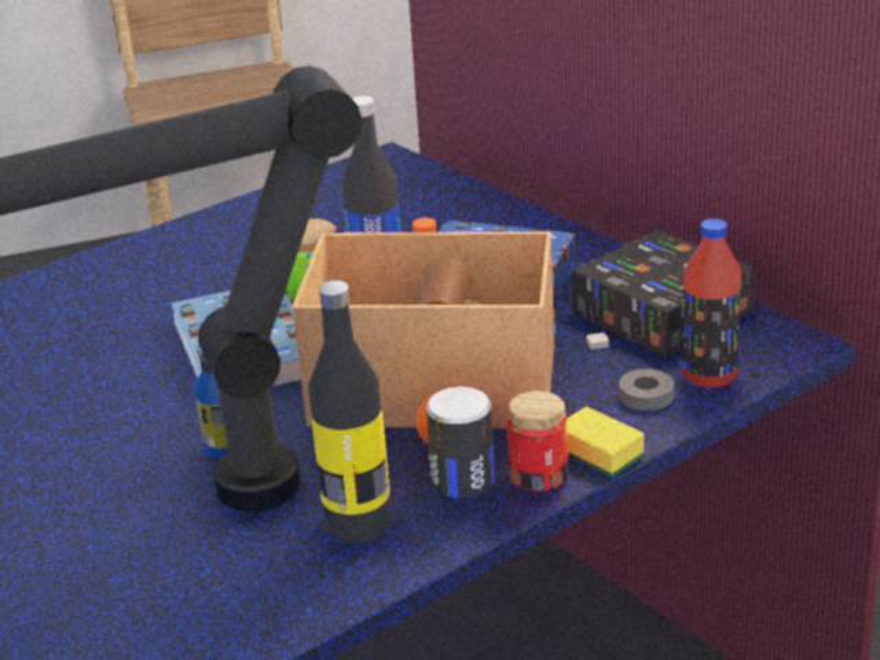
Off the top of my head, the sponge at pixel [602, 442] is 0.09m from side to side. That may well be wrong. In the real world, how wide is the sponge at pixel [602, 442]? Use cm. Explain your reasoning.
Depth ~ 178.5 cm
Edges: (567, 425), (636, 460)
Span in pixels = sqrt((636 - 567)**2 + (460 - 425)**2) = 77 px
Focal length ~ 1520 px
Physical span = depth * span in pixels / focal length = 178.5 * 77 / 1520 = 9.0 cm
